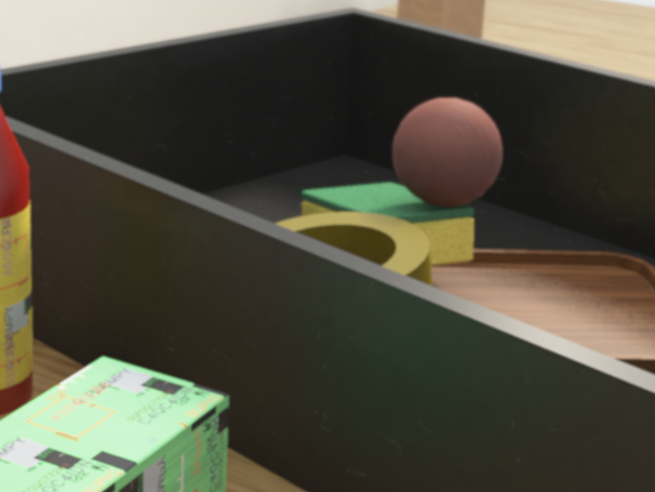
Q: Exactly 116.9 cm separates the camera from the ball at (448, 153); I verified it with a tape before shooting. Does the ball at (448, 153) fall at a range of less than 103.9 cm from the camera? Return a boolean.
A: false
